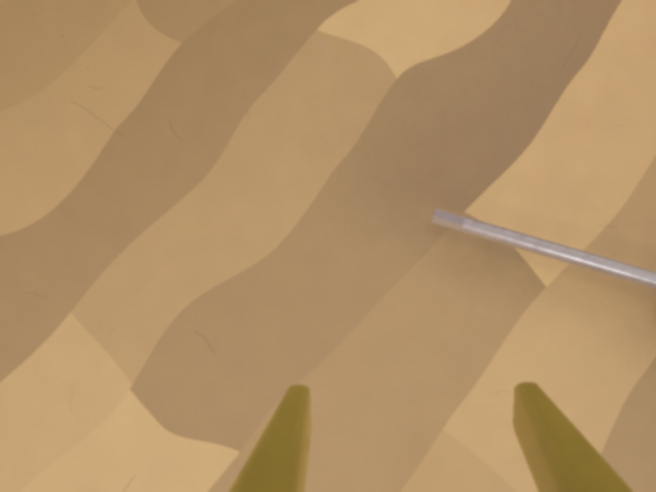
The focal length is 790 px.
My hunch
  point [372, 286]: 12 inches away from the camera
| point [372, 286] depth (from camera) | 10 inches |
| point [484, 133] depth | 11 inches |
